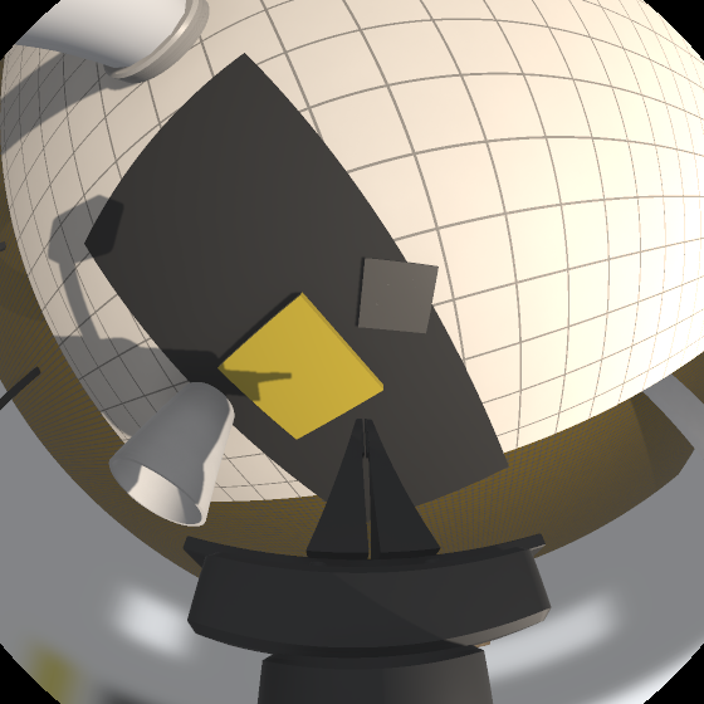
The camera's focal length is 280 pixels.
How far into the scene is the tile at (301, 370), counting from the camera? 202 mm
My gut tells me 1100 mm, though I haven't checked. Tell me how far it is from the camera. 202 mm
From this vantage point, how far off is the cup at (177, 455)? 148 mm
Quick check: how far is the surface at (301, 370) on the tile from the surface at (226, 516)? 2509 mm
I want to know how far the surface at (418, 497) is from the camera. 290 mm
